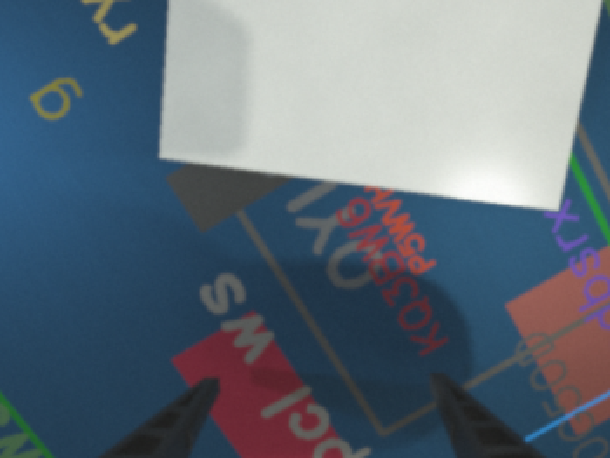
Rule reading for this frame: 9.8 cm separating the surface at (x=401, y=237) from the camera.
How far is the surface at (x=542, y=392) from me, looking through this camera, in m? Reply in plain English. The surface at (x=542, y=392) sits 0.101 m from the camera.
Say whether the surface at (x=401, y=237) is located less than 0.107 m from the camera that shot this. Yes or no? yes
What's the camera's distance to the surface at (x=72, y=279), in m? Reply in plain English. The scene depth at the surface at (x=72, y=279) is 0.105 m.
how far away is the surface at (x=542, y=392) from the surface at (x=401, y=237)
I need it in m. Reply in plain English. The direct distance between the surface at (x=401, y=237) and the surface at (x=542, y=392) works out to 0.052 m.
